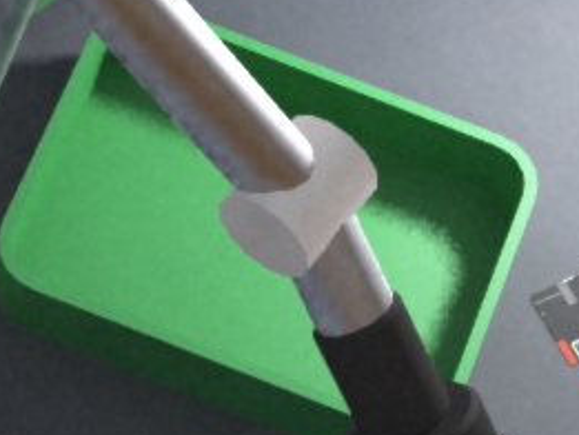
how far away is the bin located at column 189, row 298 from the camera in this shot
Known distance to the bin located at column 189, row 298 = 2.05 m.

2.05 m.

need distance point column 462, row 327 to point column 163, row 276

About 0.22 m.

